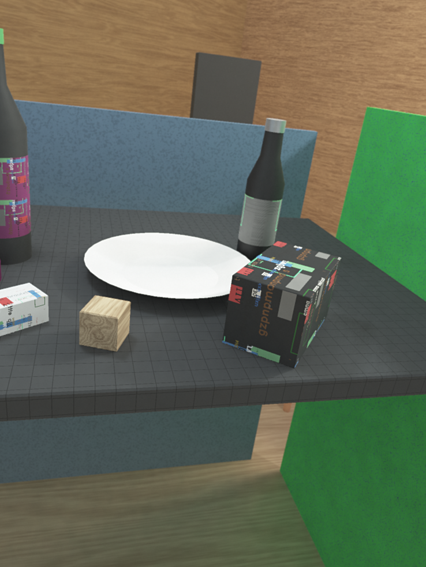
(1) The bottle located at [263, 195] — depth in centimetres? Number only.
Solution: 71.3
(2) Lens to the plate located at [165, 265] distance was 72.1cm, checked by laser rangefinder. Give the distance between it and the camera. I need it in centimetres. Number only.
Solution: 72.1
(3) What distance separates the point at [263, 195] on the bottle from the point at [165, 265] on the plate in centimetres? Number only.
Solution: 18.5
